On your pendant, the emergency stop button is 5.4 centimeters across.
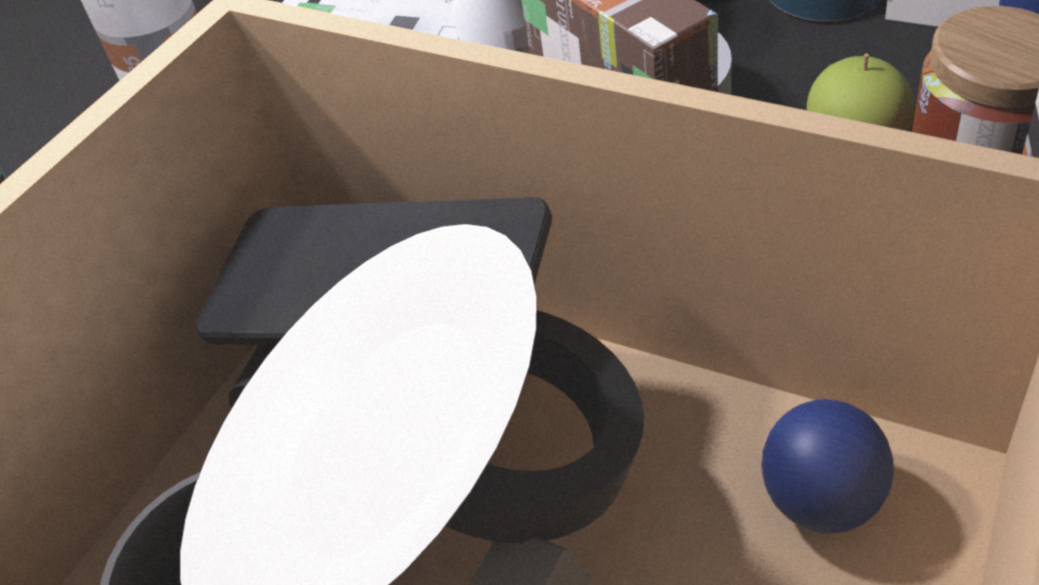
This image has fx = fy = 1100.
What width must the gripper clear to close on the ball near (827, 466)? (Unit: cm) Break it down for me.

Depth ~ 46.1 cm
Edges: (761, 466), (893, 466)
Span in pixels = 893 - 761 = 132 px
True span = depth * span in pixels / focal length = 46.1 * 132 / 1100 = 5.5 cm
